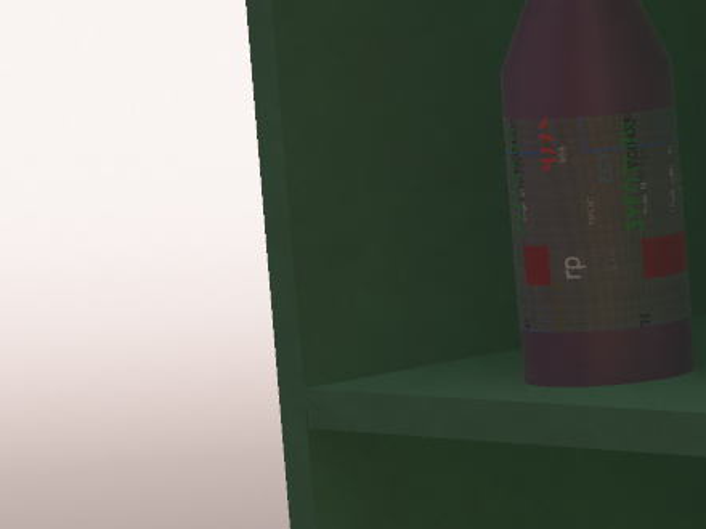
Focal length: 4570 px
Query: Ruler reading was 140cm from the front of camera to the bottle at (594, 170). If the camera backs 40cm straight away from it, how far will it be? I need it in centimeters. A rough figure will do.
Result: 180cm
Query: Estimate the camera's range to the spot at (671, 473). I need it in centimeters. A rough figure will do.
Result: 157cm
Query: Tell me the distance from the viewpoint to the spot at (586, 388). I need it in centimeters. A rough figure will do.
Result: 140cm
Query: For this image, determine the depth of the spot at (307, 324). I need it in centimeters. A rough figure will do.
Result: 146cm
